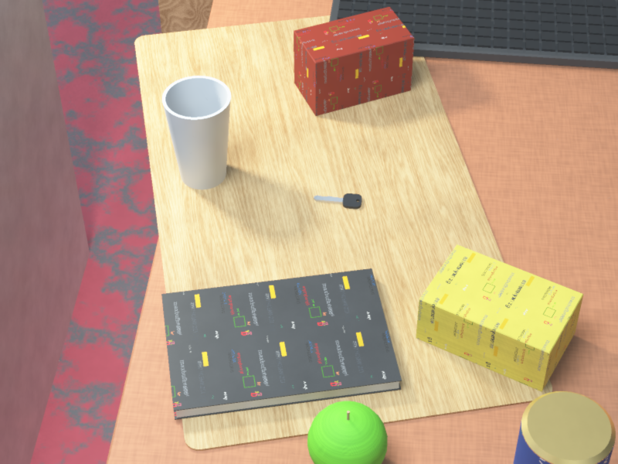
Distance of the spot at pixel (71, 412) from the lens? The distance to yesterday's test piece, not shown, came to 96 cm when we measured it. 211.5 cm
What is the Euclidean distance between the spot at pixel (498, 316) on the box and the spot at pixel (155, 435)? 32.7 cm
